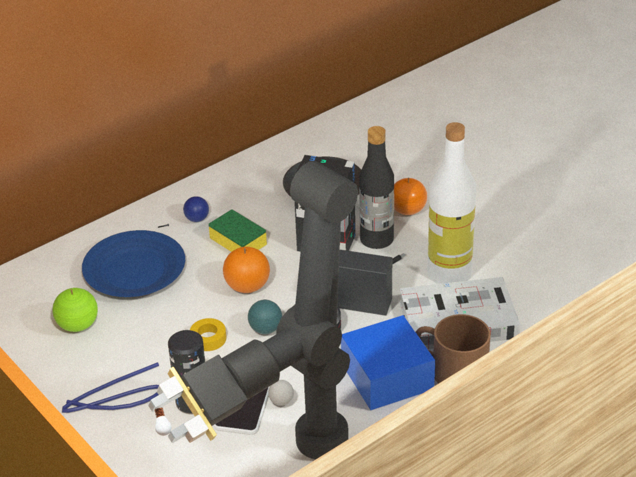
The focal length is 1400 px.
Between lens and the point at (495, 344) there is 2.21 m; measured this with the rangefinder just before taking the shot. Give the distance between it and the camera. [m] 2.21
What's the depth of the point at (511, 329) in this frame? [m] 2.2
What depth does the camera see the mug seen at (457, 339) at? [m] 2.17
